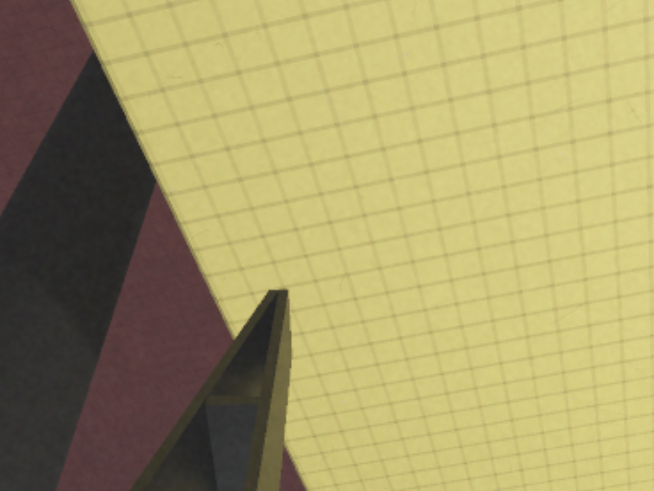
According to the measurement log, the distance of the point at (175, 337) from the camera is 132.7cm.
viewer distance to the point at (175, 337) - 132.7cm
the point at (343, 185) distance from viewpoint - 26.2cm
